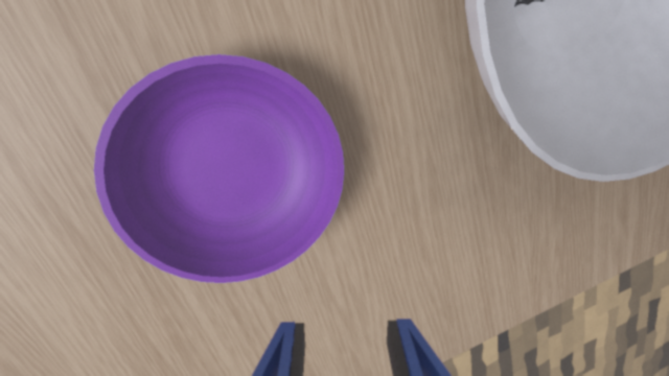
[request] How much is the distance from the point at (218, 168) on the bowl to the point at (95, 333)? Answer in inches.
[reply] 4
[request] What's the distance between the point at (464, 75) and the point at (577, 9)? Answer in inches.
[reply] 2.7
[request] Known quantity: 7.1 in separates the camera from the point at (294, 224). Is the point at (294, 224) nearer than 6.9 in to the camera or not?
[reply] no
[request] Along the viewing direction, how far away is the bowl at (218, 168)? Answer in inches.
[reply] 6.7
